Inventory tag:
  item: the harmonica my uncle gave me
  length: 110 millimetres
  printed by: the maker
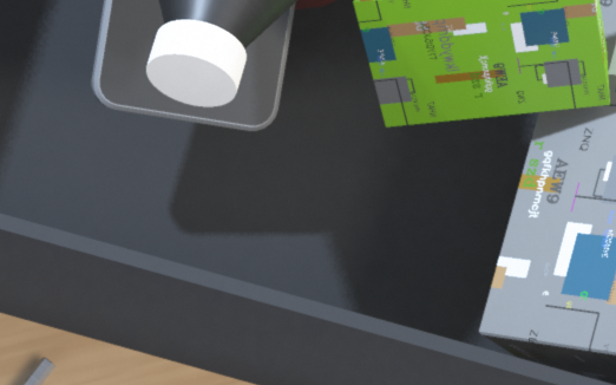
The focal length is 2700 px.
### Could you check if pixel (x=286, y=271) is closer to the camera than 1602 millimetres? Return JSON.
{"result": true}

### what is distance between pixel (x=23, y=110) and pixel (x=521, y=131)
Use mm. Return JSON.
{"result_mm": 194}

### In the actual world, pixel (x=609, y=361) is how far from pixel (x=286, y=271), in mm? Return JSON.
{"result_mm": 144}

